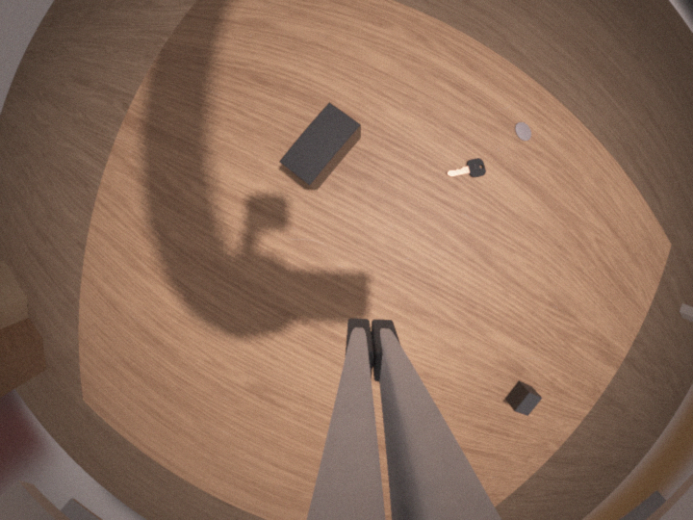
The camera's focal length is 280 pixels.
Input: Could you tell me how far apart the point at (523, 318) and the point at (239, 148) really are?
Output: 35.1 cm
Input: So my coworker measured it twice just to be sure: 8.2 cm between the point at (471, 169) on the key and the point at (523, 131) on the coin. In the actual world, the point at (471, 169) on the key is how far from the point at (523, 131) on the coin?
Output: 8.2 cm
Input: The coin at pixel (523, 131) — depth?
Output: 22.7 cm
